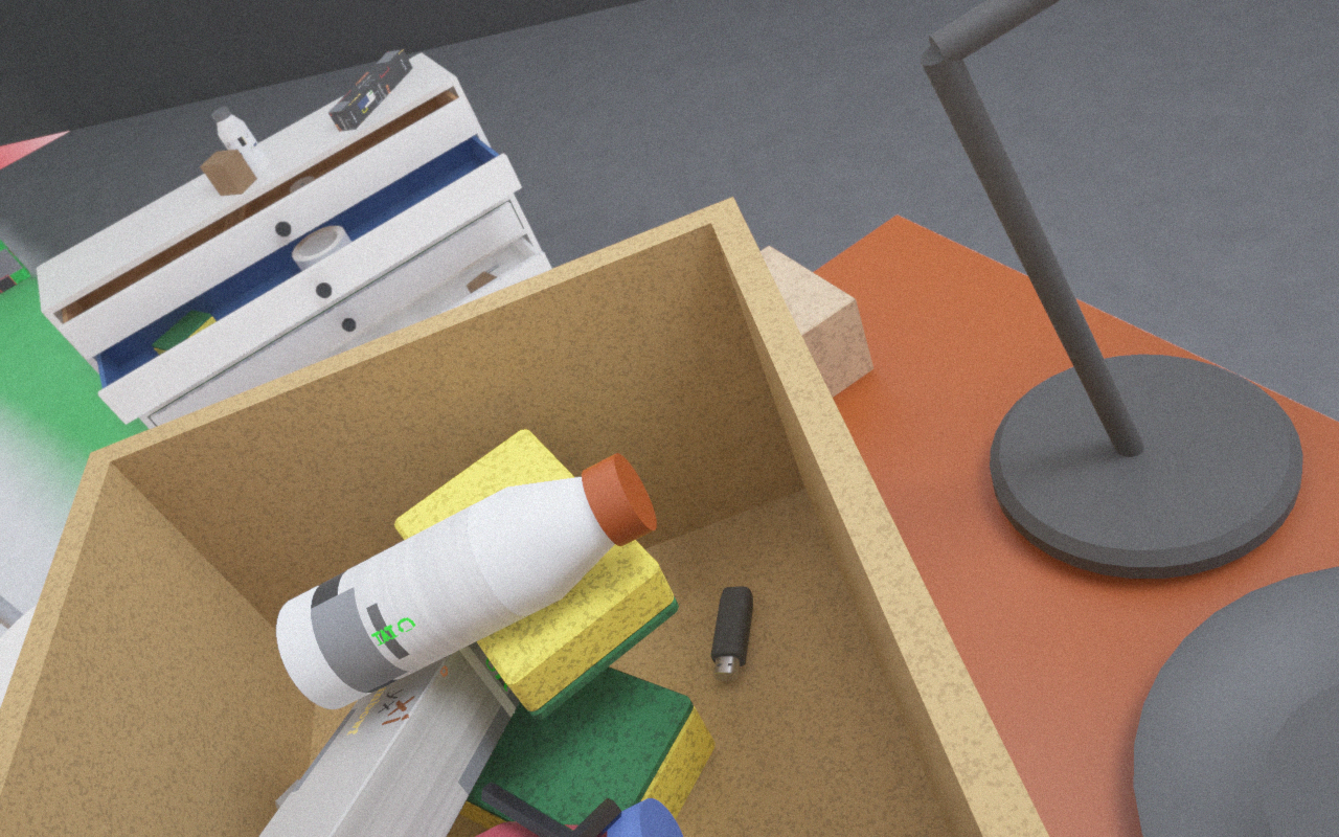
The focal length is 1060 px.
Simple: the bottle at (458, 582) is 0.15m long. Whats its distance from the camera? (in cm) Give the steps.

Actual size ≈ 15.0 cm, as given
Endpoints: (285, 667), (645, 487)
Size in the image = √((645 − 285)² + (667 − 487)²) = 402 px
Distance = focal length × actual size / size in the image = 1060 × 15.0 / 402 = 39.6 cm
